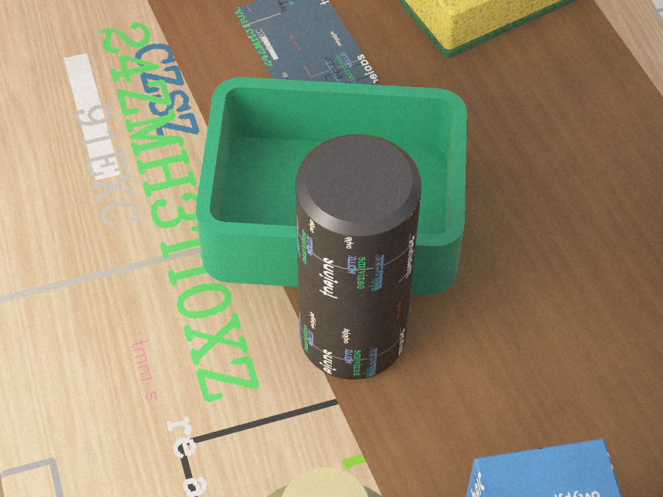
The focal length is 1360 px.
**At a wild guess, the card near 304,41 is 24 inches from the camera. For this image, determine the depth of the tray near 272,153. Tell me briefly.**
Depth: 29 inches.

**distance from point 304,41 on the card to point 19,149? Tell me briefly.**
Straight line: 6.8 inches.

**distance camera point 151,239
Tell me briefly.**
Its depth is about 28 inches.

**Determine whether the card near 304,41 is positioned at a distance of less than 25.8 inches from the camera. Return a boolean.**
False

